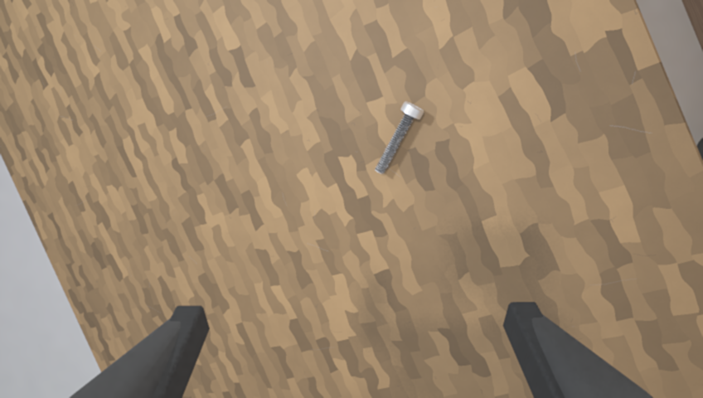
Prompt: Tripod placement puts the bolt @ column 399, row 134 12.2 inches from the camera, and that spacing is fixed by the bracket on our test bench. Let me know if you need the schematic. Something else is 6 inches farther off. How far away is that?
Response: 18.2 inches

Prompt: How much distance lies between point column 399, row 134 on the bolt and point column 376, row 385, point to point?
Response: 9.9 inches

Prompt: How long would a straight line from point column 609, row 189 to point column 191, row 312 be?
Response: 11.4 inches

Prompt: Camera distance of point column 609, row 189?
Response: 10.6 inches

